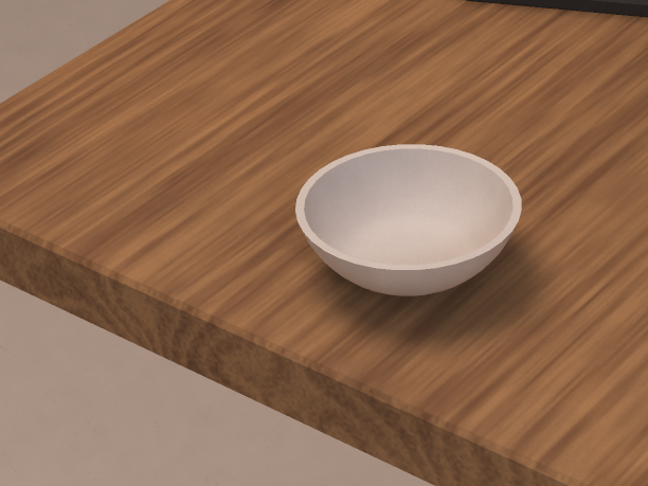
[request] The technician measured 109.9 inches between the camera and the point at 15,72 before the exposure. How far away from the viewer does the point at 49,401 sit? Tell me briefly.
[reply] The point at 49,401 is at a depth of 86.8 inches.
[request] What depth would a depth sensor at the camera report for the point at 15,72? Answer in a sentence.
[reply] In camera coordinates, the point at 15,72 has a depth of 109.9 inches.
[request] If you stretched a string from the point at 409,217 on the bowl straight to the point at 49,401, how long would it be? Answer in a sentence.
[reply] Measured point to point, the point at 409,217 on the bowl and the point at 49,401 are 54.3 inches apart.
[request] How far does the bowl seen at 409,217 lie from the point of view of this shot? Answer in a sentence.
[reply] The camera sees the bowl seen at 409,217 at a depth of 34.6 inches.
